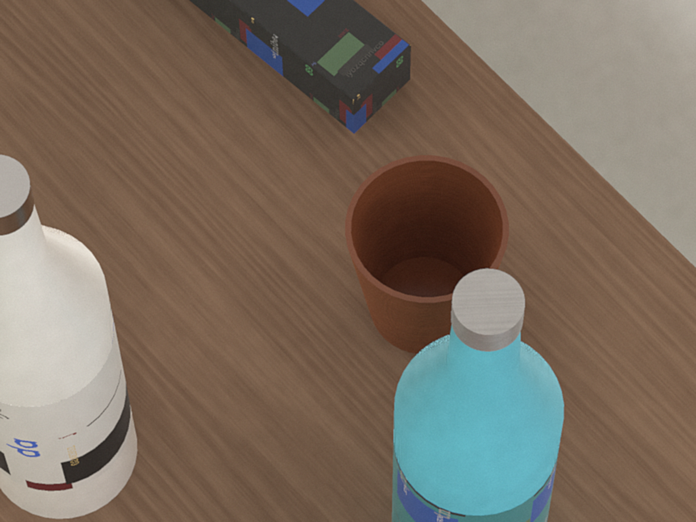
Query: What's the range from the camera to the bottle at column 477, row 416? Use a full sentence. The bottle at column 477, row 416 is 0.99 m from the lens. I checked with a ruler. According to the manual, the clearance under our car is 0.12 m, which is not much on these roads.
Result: Seen from the camera, the bottle at column 477, row 416 lies at a depth of 0.99 m.
